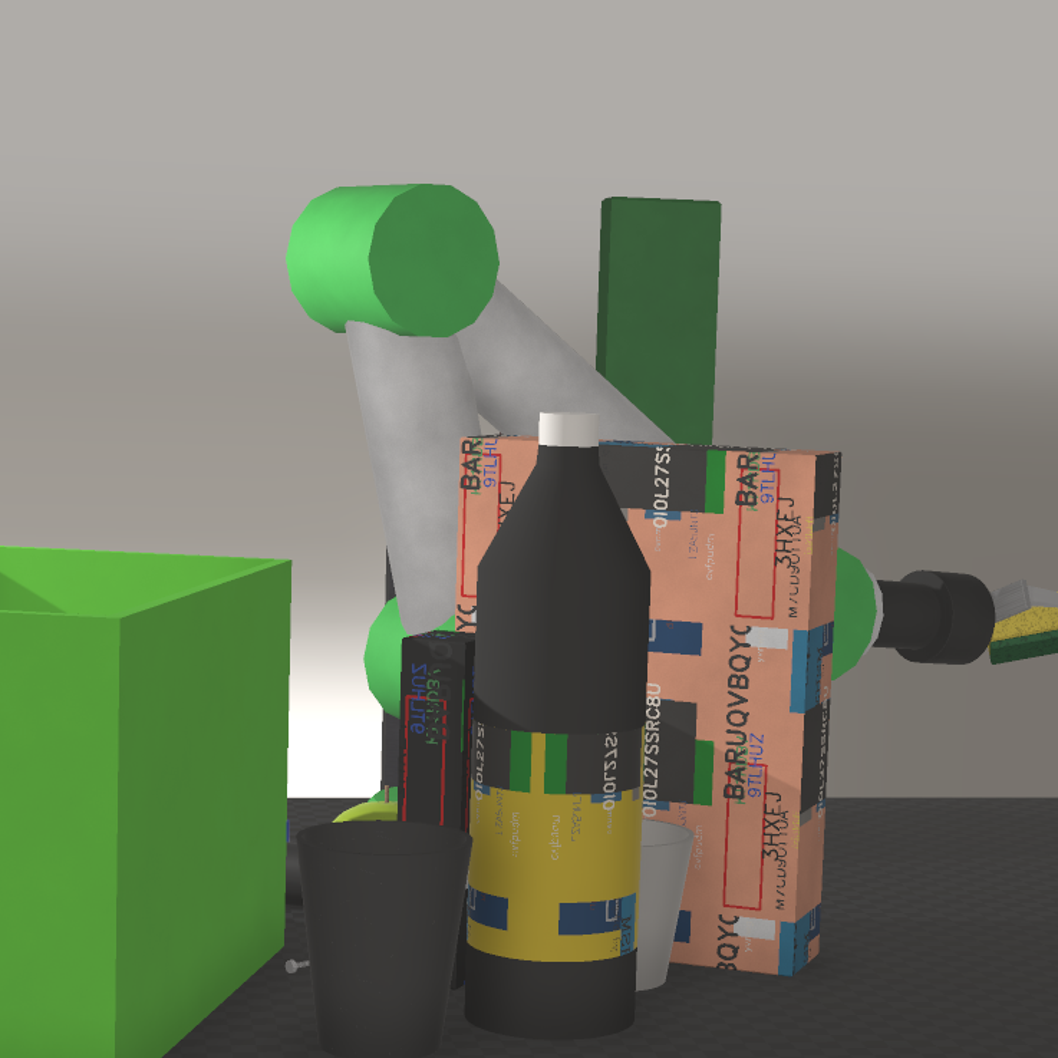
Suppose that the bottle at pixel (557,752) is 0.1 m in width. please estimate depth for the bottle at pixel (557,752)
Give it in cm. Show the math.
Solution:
Physical size = 10.0 cm (given)
Endpoints: (472, 723), (644, 728)
Size in pixels = √((644 - 472)² + (728 - 723)²) = 172 px
Focal length ≈ 2590 px
Depth = focal length · physical size / size in pixels = 2590 · 10.0 / 172 = 150.6 cm
